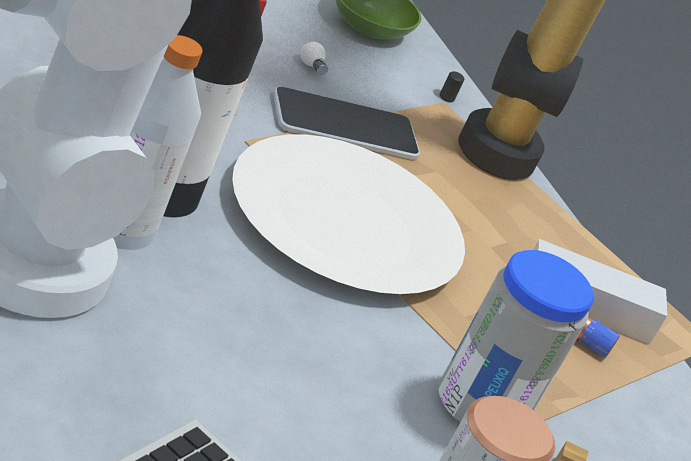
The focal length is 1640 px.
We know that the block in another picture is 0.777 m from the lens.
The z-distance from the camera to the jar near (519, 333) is 1.35 m.
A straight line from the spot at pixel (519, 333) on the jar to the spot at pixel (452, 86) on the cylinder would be 0.564 m long.
